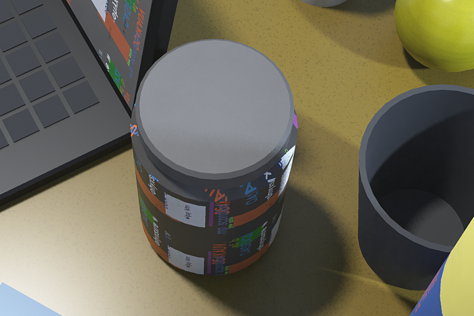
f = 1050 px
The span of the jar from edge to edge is 3 inches.
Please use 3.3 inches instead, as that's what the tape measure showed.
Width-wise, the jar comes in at 3.3 inches.
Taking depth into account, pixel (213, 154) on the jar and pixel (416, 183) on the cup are 7.5 inches apart.
